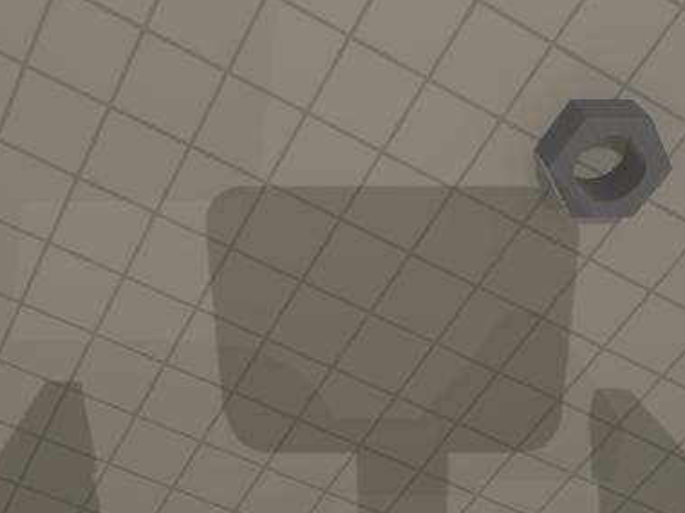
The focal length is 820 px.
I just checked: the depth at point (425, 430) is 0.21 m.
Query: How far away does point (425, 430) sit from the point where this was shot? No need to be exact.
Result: 0.21 m.
